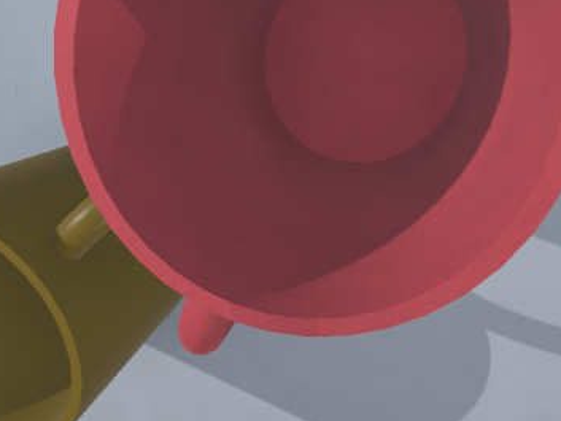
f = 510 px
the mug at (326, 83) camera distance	16.6 cm.
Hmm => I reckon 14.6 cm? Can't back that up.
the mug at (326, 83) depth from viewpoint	16.6 cm.
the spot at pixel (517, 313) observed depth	17.9 cm.
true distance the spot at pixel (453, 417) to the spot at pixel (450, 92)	12.4 cm.
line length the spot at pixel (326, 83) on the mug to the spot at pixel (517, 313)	10.3 cm.
